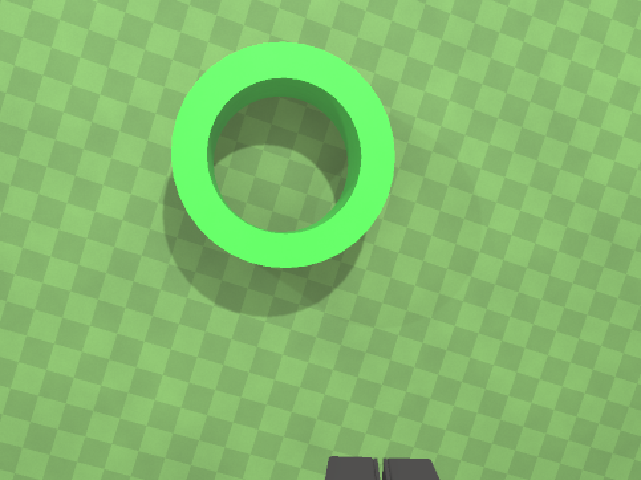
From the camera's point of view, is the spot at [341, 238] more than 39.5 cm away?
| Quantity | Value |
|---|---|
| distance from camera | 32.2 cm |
no
